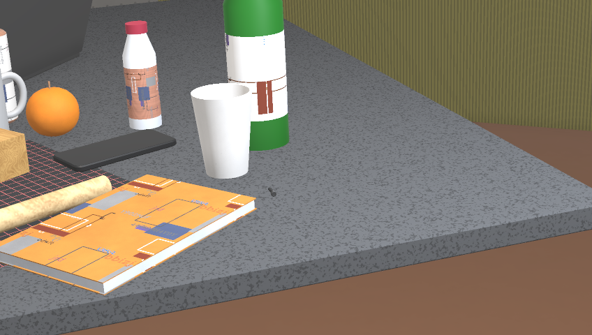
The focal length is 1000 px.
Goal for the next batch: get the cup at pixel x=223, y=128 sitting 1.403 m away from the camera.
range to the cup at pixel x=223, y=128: 1.176 m
